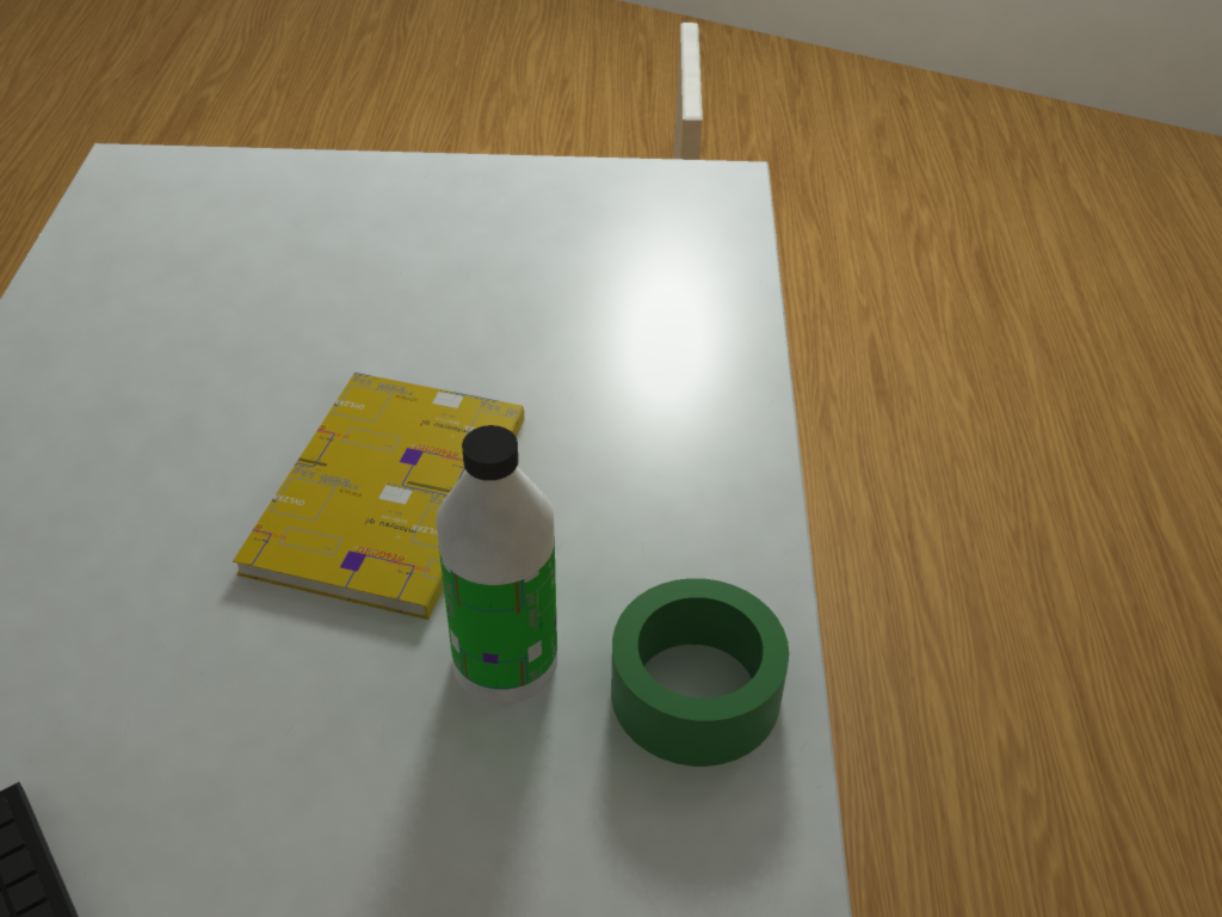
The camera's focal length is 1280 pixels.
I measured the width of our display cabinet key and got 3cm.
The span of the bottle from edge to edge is 6cm.
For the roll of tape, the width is 10cm.
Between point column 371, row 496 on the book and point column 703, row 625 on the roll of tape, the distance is 26cm.
